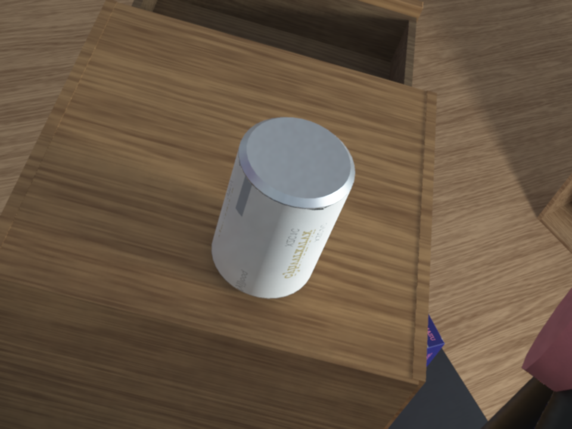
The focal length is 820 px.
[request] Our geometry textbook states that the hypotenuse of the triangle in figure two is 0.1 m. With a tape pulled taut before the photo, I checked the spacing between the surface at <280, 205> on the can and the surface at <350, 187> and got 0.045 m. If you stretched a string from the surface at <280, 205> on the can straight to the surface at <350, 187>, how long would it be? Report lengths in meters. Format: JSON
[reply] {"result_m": 0.045}
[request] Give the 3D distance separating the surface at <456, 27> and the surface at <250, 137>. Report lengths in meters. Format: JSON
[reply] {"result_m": 2.429}
